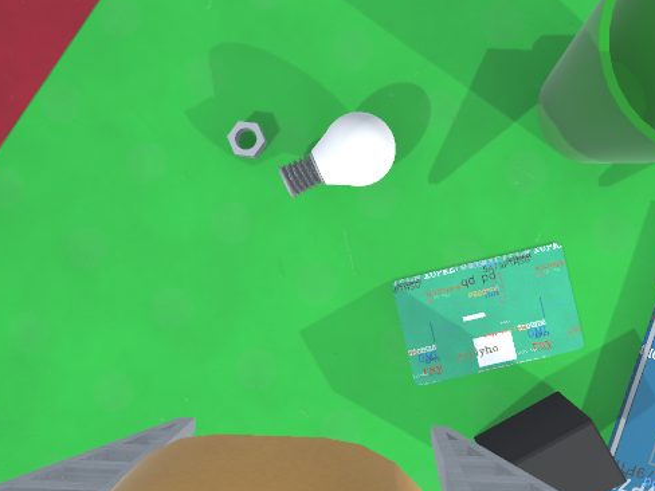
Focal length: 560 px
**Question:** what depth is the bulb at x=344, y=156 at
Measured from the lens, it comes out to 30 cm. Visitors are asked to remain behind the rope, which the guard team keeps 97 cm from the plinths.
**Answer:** 30 cm

